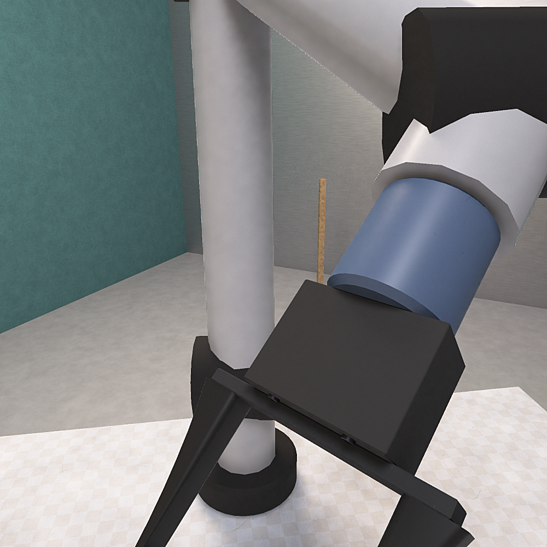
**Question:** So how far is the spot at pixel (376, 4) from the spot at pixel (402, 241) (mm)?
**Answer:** 143mm.

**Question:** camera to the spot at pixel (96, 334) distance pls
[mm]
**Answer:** 2265mm.

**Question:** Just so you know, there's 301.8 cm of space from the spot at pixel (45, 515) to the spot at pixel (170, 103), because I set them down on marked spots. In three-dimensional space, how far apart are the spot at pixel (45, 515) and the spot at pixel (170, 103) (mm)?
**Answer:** 3018mm.

